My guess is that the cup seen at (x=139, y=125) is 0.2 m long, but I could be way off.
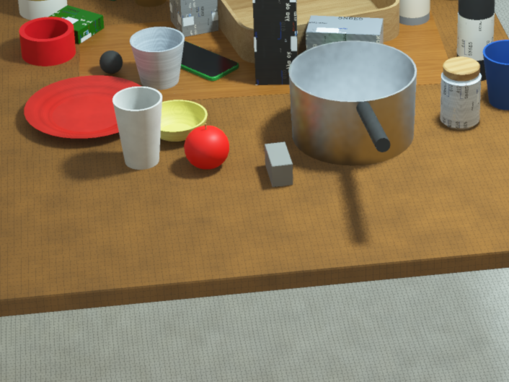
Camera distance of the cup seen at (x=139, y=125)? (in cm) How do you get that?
Actual size ≈ 12.8 cm
Opposite edges: (137, 87), (137, 169)
Size in pixels = 169 − 87 = 82 px
Focal length ≈ 1760 px
Depth = focal length × actual size ÷ size in pixels = 1760 × 12.8 ÷ 82 = 274.7 cm
